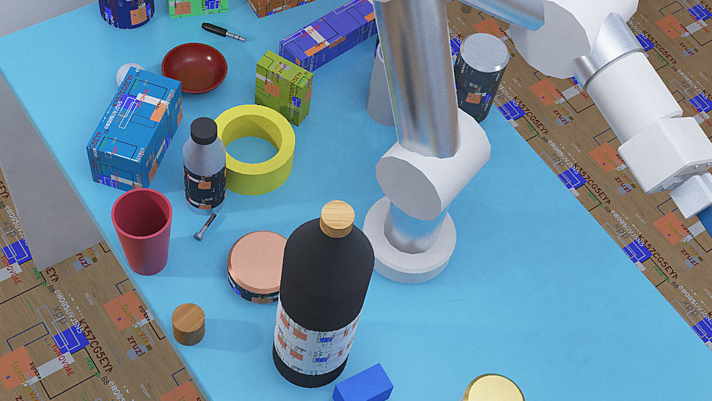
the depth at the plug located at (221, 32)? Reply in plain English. It's roughly 1344 mm from the lens.
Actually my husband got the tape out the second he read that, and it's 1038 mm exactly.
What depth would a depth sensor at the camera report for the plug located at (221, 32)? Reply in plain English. No need to estimate: it's 1038 mm.
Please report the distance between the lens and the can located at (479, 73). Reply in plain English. It's 947 mm away.
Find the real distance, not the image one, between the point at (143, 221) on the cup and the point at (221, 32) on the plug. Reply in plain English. 265 mm
